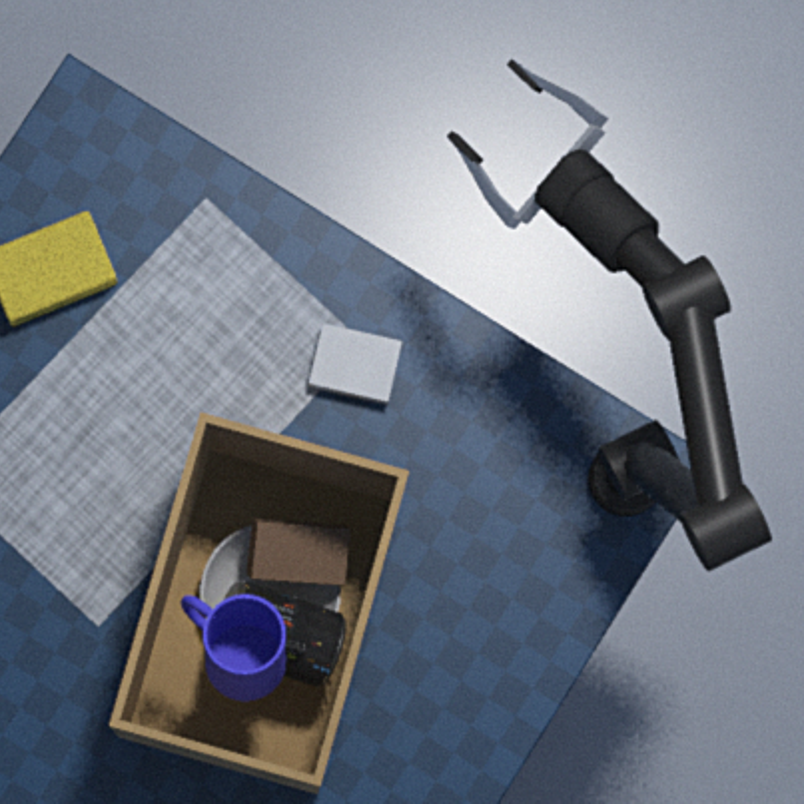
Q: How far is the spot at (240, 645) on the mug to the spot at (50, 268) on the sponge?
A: roughly 43 centimetres
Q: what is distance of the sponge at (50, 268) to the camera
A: Depth: 388 centimetres.
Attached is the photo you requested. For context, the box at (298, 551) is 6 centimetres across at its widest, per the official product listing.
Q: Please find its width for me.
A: 6 centimetres
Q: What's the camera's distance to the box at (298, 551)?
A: 396 centimetres from the camera.
